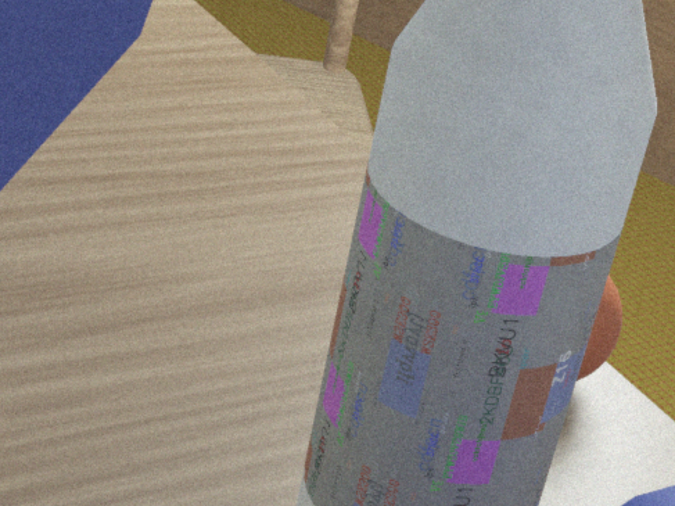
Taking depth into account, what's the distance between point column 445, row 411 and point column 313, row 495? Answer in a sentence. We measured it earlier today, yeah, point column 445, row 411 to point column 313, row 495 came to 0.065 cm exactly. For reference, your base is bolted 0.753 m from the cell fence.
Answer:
About 0.065 m, going by the photo. Is 0.065 cm a typo?
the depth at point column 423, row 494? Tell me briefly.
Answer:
0.469 m, roughly.
